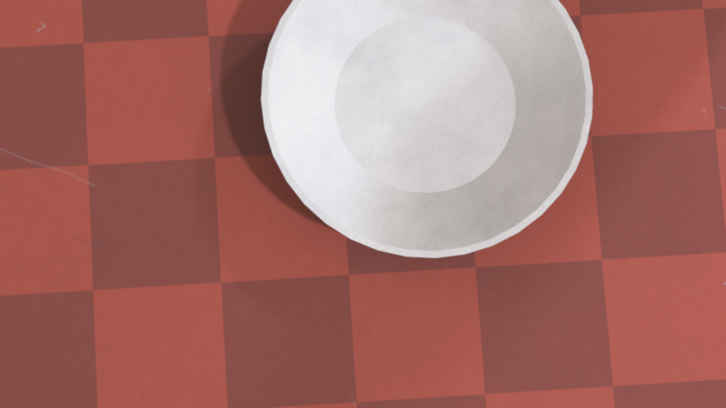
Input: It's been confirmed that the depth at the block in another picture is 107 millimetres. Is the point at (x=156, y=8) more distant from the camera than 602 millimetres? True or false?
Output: true
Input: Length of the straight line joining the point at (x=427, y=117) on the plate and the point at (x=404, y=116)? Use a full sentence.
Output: A string stretched from the point at (x=427, y=117) on the plate to the point at (x=404, y=116) would measure 10 millimetres.
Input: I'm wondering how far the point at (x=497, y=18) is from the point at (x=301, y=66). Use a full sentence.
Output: Between the point at (x=301, y=66) and the point at (x=497, y=18), the distance is 90 millimetres.
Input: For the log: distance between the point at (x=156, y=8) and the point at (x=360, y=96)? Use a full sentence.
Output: Measured point to point, the point at (x=156, y=8) and the point at (x=360, y=96) are 99 millimetres apart.
